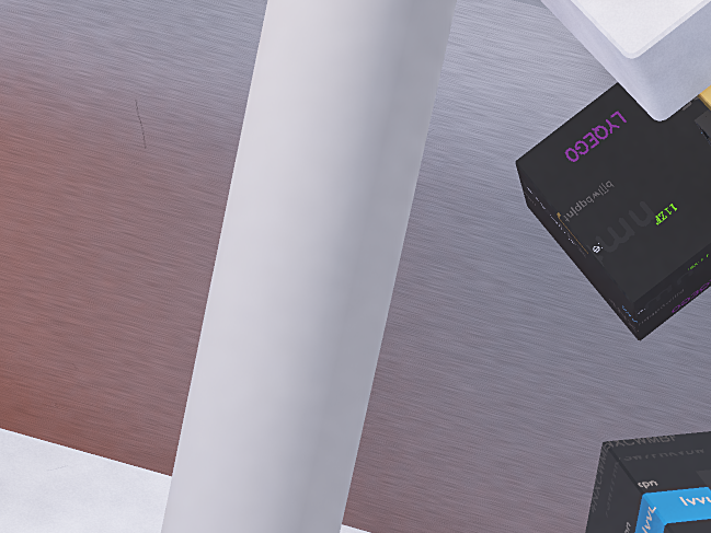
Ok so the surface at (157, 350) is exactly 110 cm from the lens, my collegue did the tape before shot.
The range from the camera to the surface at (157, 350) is 110 cm.
